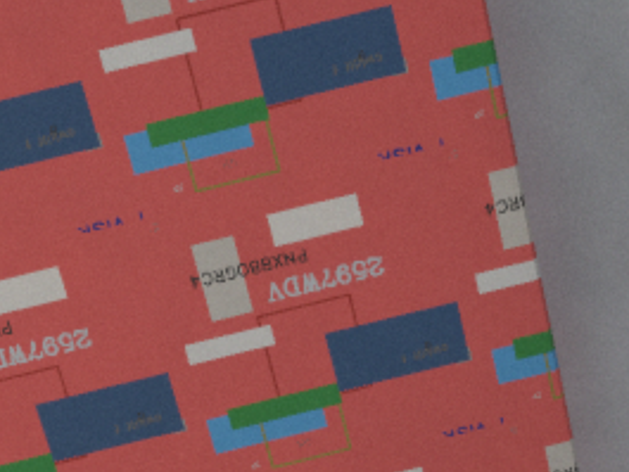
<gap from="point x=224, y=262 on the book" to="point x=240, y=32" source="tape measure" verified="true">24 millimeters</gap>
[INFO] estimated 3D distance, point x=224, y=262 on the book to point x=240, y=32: 24 millimeters
